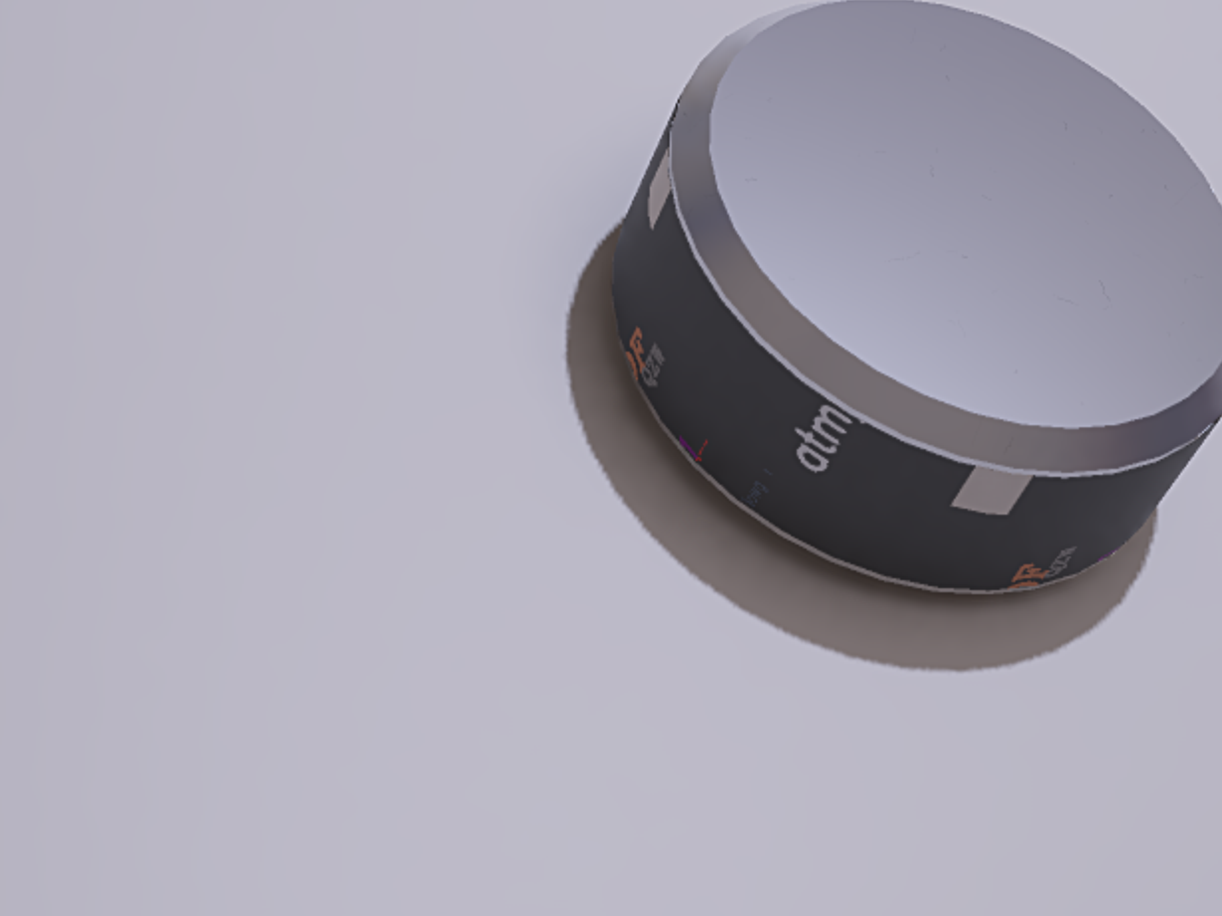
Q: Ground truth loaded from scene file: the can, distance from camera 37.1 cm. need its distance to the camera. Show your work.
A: Distance = 37.1 cm (your figure)
No estimate is needed, so the answer is 37.1 cm.
